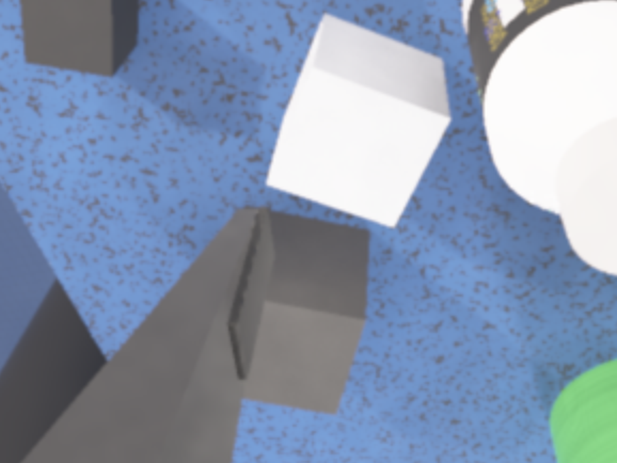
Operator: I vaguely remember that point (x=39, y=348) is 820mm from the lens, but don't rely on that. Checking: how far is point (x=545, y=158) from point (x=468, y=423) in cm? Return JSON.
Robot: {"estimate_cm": 22.8}
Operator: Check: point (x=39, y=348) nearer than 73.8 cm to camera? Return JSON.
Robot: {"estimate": true}
